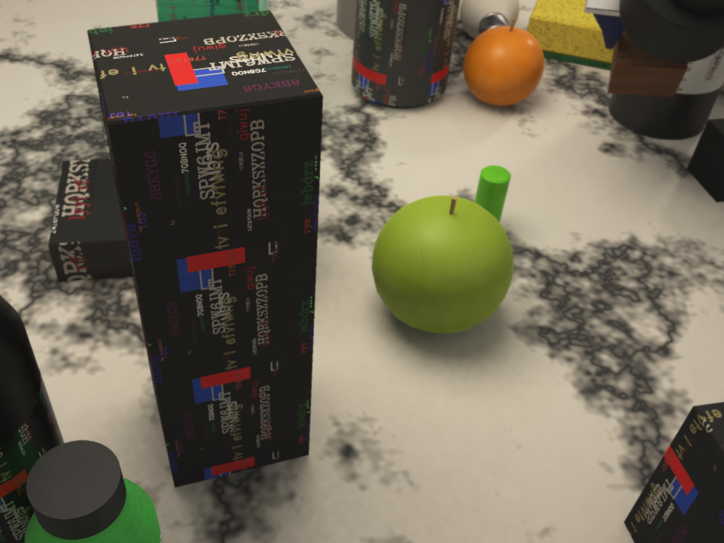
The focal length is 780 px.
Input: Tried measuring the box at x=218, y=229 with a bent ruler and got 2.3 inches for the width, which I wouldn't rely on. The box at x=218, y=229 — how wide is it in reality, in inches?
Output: 2.7 inches
